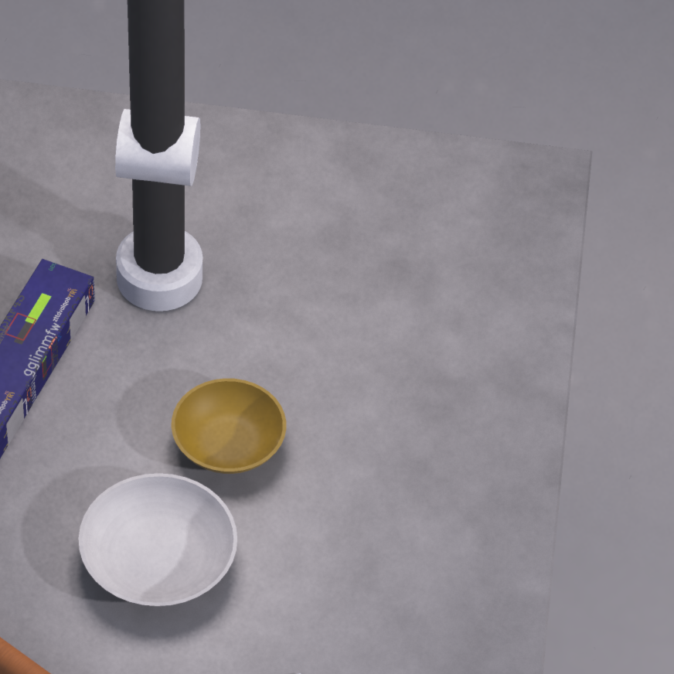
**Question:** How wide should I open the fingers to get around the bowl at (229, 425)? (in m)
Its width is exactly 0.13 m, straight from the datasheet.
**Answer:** Based on your figure, 0.13 m.

